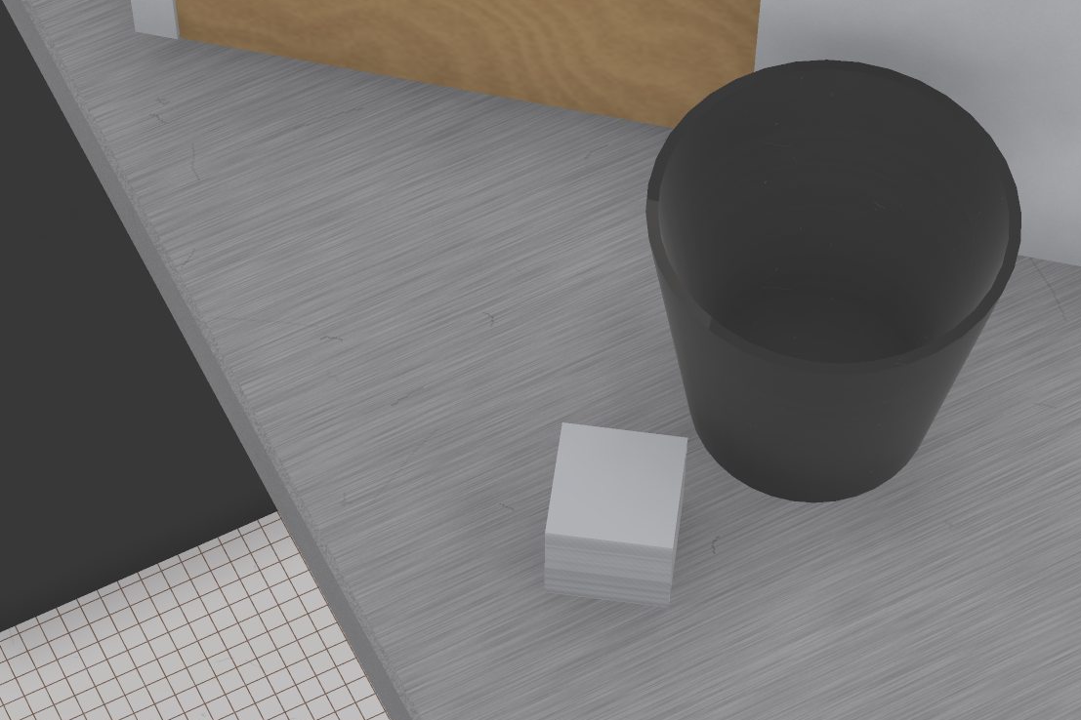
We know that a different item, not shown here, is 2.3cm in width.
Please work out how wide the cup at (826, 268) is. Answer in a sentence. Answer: The cup at (826, 268) measures 8.8cm across.
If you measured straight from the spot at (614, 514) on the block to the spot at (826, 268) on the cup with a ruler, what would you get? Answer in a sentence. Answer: A string stretched from the spot at (614, 514) on the block to the spot at (826, 268) on the cup would measure 10.3cm.
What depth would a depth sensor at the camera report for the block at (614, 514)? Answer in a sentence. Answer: Relative to the camera, the block at (614, 514) sits at a depth of 91.6cm.
